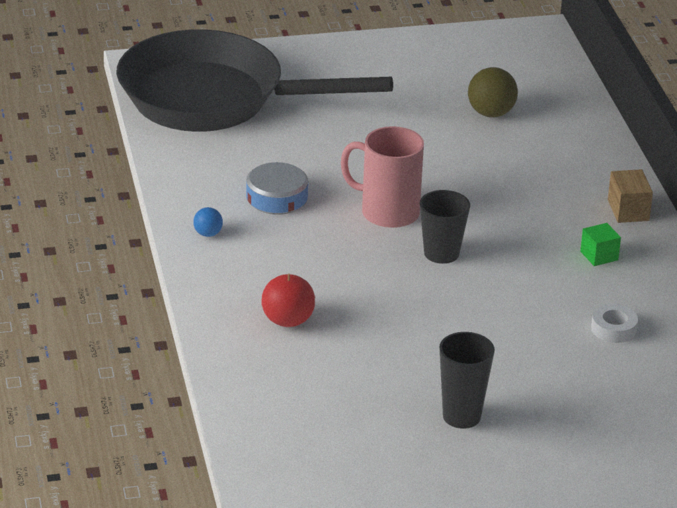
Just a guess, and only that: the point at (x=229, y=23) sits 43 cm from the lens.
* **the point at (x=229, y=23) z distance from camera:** 549 cm
